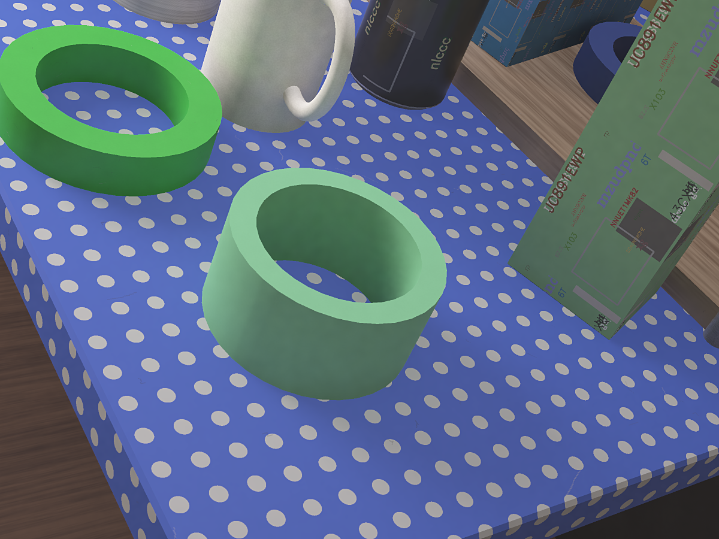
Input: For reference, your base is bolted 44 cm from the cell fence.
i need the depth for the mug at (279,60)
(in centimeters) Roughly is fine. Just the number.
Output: 57
